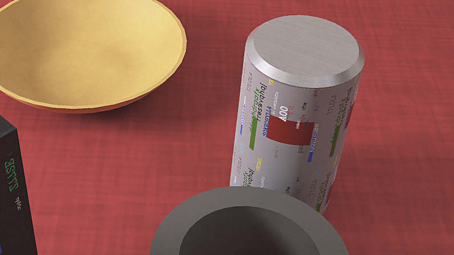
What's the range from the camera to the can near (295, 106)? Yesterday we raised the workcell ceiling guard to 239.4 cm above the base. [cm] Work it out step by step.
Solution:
Actual size ≈ 10.4 cm
Edge pixels: (270, 189), (314, 17)
Size in pixels = √((314 − 270)² + (189 − 17)²) = 178 px
Focal length ≈ 730 px
Depth = focal length × actual size / size in pixels = 730 × 10.4 / 178 = 42.7 cm
